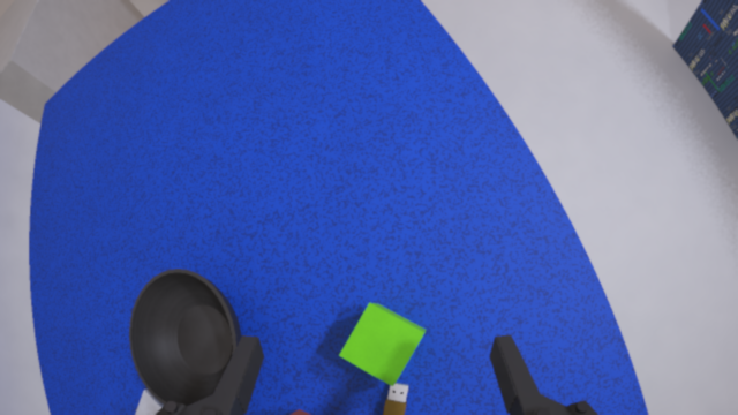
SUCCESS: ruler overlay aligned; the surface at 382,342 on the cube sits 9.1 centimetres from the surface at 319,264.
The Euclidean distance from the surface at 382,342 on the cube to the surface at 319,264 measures 9.1 centimetres.
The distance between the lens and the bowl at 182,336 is 28 centimetres.
